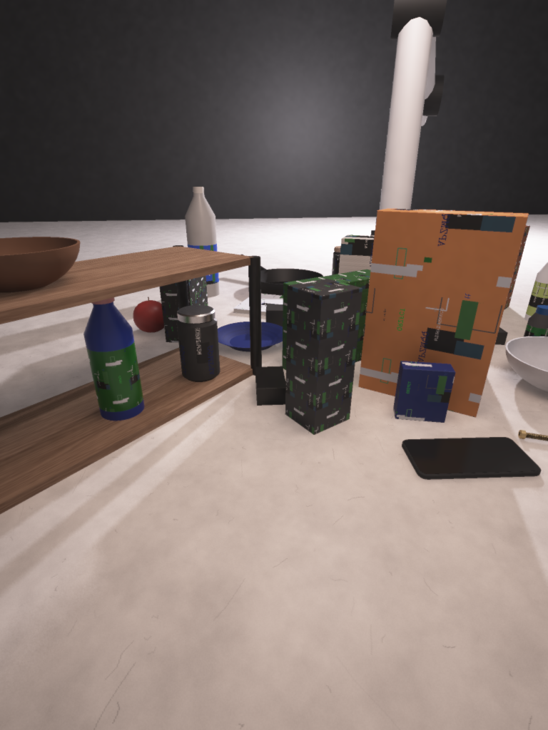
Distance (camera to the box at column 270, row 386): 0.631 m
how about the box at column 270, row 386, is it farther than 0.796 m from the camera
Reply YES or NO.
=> NO
